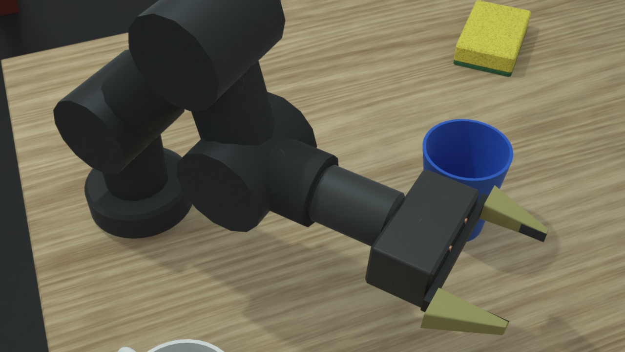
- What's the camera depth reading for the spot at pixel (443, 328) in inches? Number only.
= 21
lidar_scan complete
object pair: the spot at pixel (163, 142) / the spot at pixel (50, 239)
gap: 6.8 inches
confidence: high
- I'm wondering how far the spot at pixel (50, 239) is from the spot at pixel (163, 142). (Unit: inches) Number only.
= 6.8
